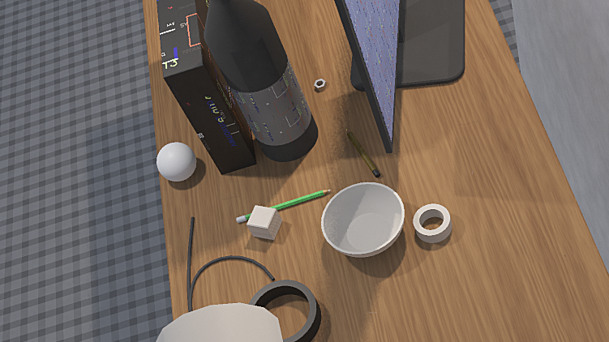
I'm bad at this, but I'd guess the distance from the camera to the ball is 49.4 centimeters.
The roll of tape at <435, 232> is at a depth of 118 centimeters.
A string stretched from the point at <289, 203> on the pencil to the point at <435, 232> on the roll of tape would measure 21.9 centimeters.
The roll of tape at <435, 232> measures 4.7 centimeters across.
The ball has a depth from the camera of 131.5 centimeters.
